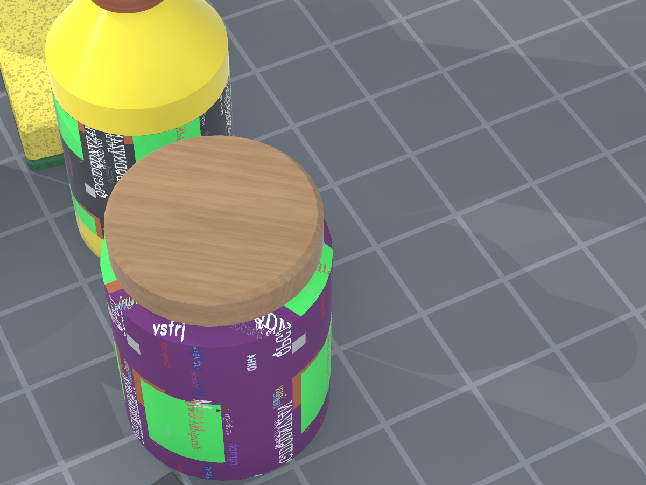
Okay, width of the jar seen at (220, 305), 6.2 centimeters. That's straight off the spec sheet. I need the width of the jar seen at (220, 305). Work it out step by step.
Real size = 6.2 cm (as stated)
So the width is 6.2 cm.
